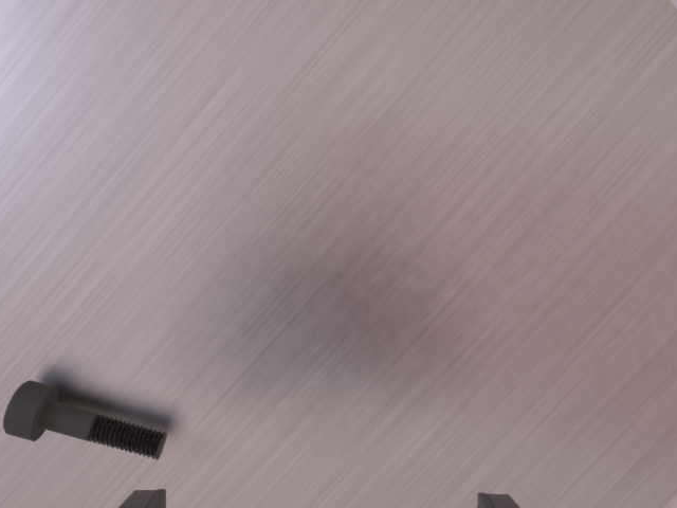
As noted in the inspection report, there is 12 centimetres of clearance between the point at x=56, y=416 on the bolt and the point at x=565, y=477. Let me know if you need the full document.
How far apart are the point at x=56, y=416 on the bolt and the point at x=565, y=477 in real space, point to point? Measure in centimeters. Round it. 12 centimetres
